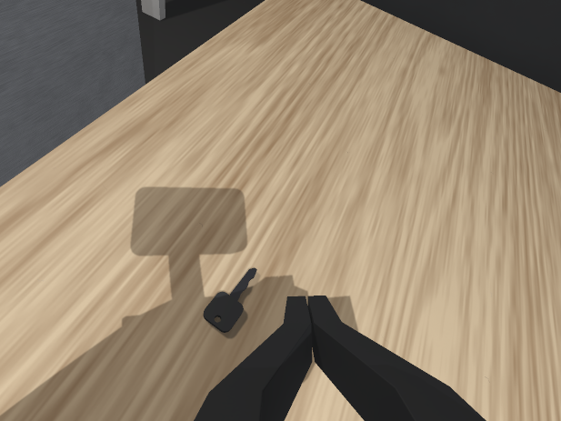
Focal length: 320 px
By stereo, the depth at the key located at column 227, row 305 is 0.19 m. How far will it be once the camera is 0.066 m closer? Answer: 0.124 m
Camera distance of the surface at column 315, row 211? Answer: 0.25 m
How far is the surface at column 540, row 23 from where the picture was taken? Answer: 0.442 m
